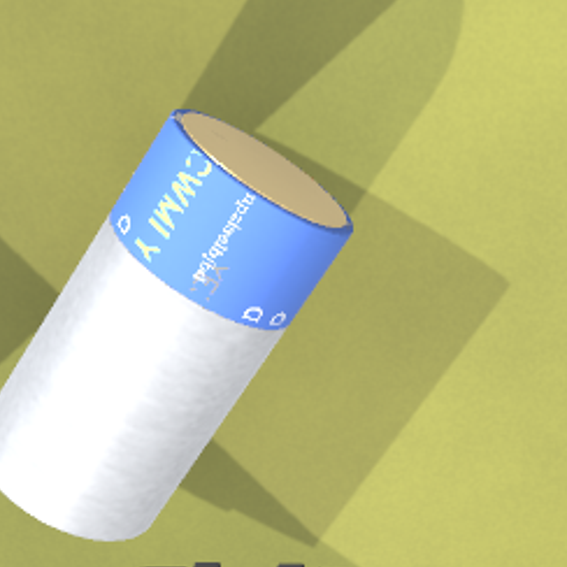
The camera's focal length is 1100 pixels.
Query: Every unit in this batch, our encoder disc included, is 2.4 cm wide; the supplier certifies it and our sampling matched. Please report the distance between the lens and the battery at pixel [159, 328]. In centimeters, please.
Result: 13 cm
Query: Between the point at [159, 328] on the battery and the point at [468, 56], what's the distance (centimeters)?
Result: 5.3 cm
